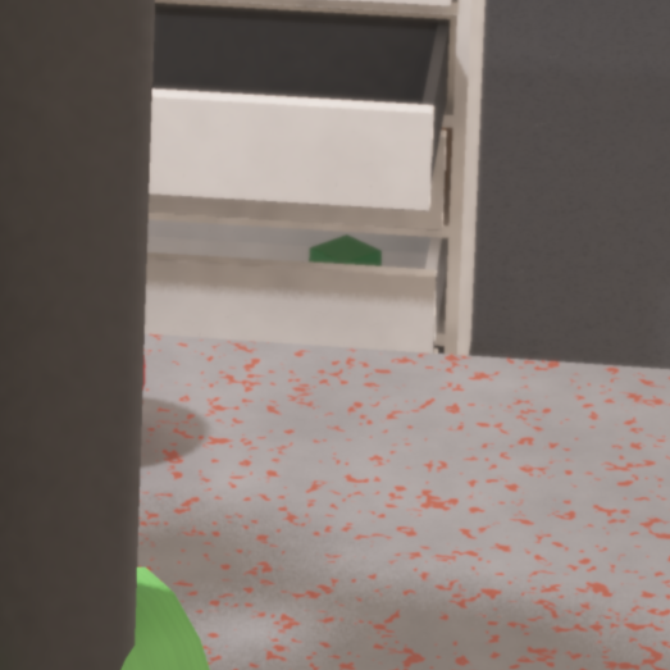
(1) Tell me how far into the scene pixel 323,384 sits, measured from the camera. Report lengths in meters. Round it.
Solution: The camera is 2.1 m from pixel 323,384.
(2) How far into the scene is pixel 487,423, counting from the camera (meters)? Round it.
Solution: It's roughly 2 m from the lens.
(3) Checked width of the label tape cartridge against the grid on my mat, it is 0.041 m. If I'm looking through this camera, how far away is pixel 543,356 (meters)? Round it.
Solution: Looks like 3.7 m.
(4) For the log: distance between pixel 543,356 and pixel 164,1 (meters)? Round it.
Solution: 0.4 m or so.
